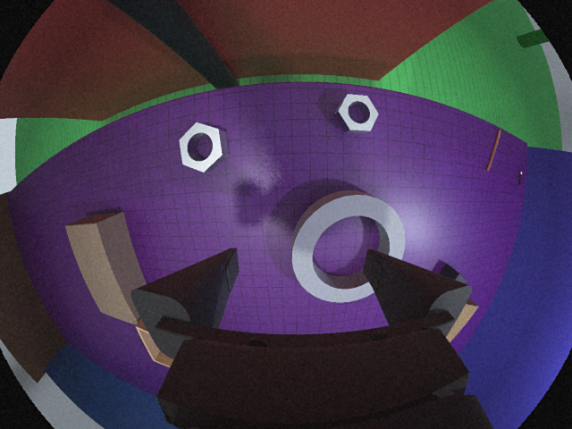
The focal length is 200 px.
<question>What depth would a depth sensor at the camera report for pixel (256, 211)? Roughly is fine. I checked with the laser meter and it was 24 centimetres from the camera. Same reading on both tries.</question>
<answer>24 centimetres</answer>
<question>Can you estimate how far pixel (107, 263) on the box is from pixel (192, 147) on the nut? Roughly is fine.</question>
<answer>~21 centimetres</answer>
